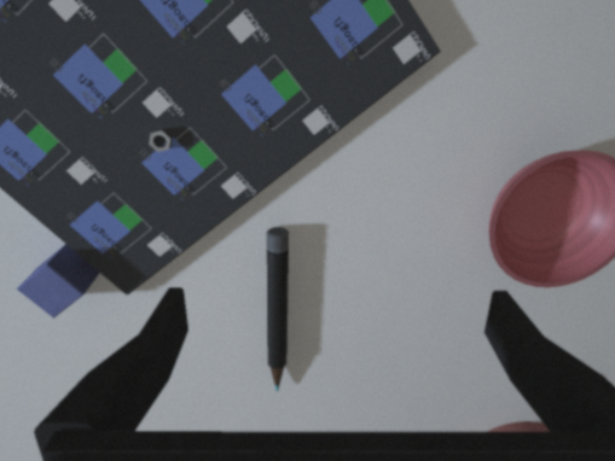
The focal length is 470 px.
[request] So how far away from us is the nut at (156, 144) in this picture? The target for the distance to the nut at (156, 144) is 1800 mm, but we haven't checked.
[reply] That's 238 mm.
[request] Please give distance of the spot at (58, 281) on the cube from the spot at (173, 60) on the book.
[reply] ~131 mm
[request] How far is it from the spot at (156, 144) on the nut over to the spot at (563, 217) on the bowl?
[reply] approx 228 mm
